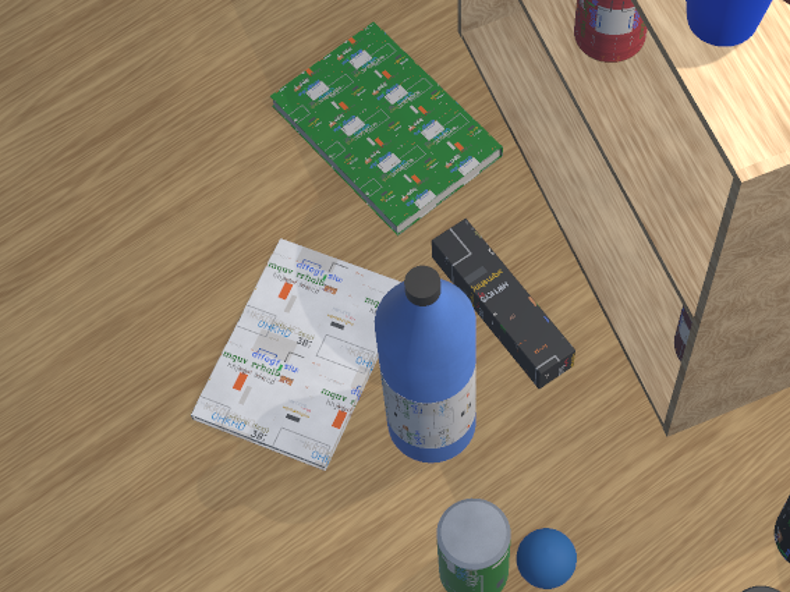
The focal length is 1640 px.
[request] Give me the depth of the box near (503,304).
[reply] ~1.64m
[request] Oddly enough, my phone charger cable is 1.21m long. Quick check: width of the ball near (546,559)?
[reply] ~0.05m
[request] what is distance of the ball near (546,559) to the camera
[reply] ~1.51m
